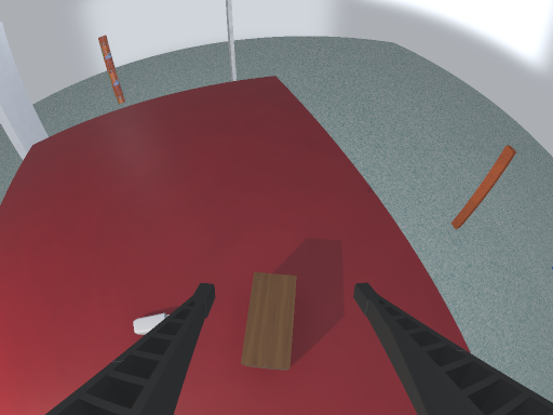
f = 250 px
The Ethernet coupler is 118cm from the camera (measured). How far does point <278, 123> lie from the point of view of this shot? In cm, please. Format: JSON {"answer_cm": 46}
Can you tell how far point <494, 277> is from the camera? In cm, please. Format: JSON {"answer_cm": 97}
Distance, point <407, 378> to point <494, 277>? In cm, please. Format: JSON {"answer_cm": 151}
